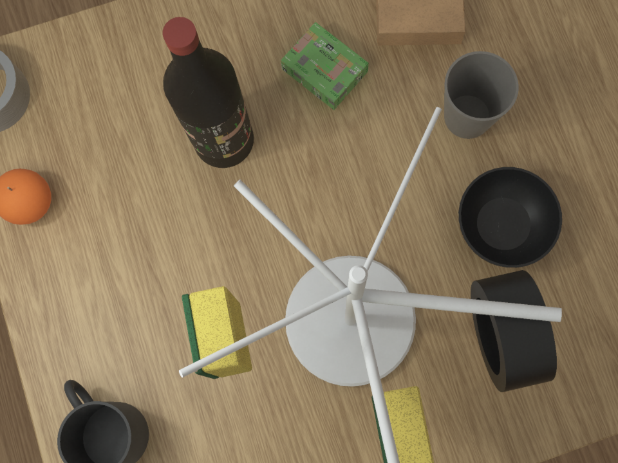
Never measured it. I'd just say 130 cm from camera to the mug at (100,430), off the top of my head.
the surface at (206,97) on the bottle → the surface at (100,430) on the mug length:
41.4 cm
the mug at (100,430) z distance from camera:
96.4 cm
